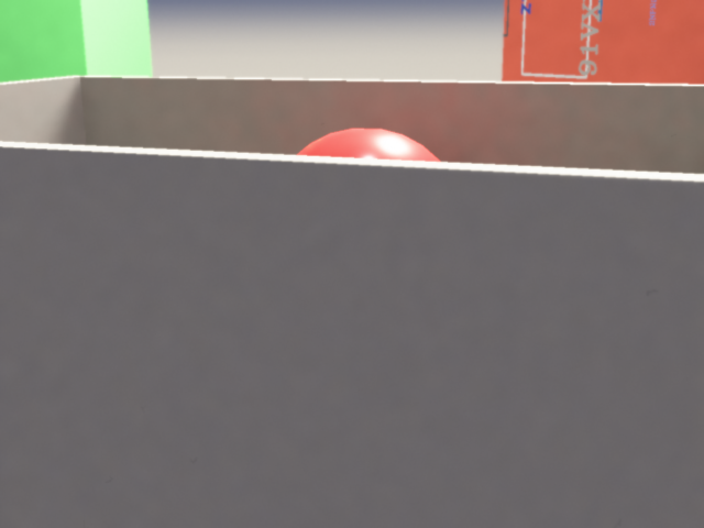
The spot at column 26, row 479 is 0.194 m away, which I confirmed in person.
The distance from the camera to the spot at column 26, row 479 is 0.194 m.
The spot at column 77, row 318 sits 0.177 m from the camera.
